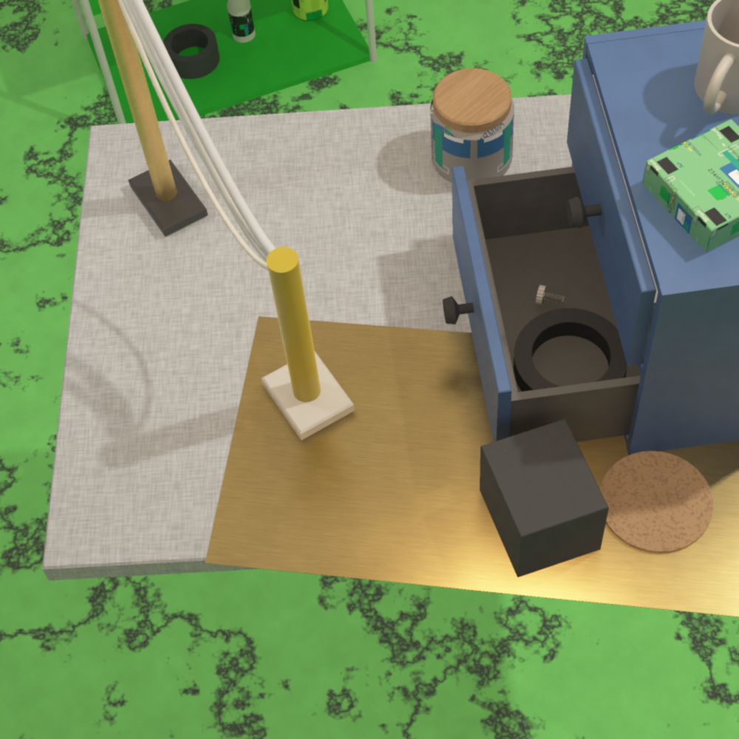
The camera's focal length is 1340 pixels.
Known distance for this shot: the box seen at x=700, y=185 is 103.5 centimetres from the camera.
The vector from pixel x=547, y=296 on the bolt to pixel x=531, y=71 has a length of 139.4 centimetres.
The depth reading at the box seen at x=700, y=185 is 103.5 centimetres.
